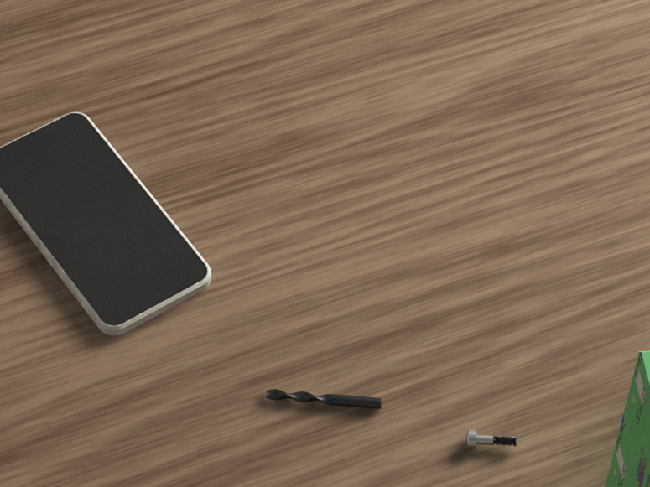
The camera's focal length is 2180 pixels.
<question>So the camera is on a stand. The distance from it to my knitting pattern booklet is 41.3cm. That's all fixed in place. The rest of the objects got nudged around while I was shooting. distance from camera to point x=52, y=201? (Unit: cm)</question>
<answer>The depth is 119.4cm.</answer>
